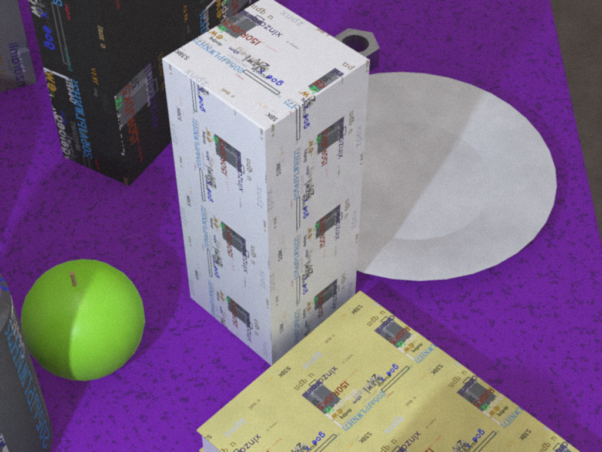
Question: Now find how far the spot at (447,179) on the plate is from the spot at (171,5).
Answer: approx. 21.3 cm

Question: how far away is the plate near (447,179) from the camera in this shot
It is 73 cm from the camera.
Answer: 73 cm

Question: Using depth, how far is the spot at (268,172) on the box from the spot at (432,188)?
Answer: approx. 23.2 cm

